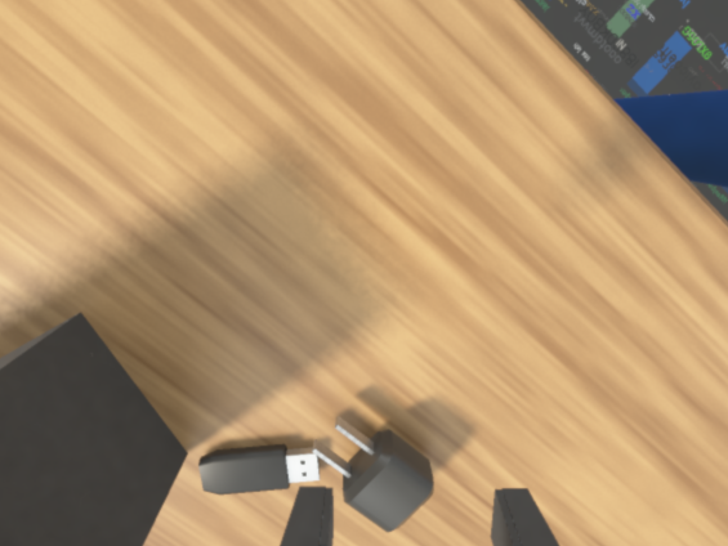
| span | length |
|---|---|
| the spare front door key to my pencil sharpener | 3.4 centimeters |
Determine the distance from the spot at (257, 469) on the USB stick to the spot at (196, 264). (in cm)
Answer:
~8.1 centimetres.
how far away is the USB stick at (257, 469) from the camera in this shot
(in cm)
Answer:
~20.5 centimetres.
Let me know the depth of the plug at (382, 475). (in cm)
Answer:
~19 centimetres.
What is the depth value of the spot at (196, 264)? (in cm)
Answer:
~18.9 centimetres.
